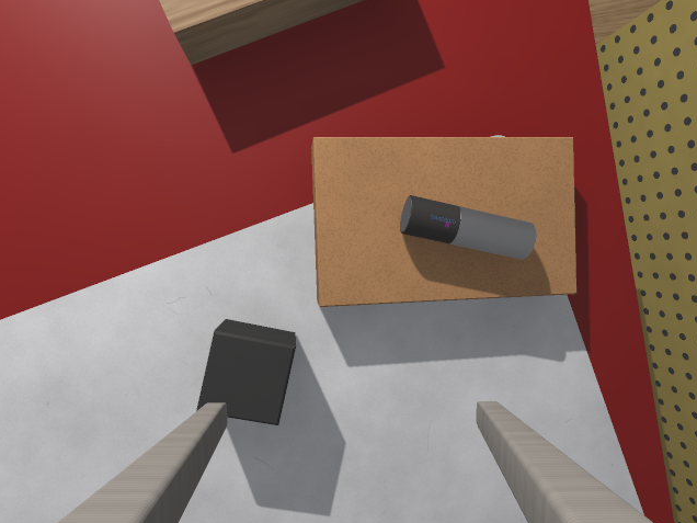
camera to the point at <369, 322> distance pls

About 268 mm.

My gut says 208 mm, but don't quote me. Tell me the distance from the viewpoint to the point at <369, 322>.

About 268 mm.

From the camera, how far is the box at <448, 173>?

About 247 mm.

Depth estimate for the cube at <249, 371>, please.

About 218 mm.

